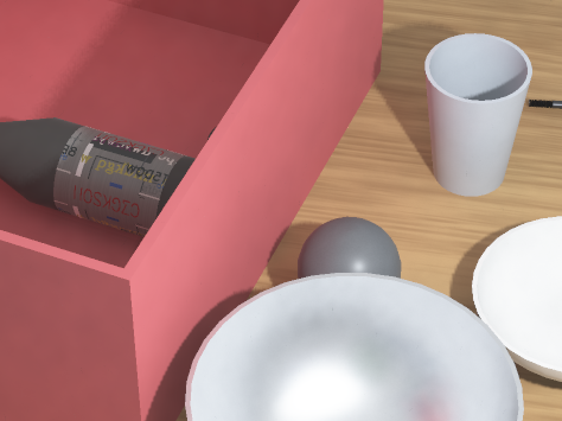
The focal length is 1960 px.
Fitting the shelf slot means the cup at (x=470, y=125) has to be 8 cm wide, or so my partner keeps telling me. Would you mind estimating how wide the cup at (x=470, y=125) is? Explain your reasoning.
Distance from the camera: about 130.2 cm
Edge pixels: (428, 102), (517, 126)
Apparent span = sqrt((517 - 428)^2 + (126 - 102)^2) = 92 px
Physical span = distance from the camera * apparent span / focal length = 130.2 * 92 / 1960 = 6.1 cm
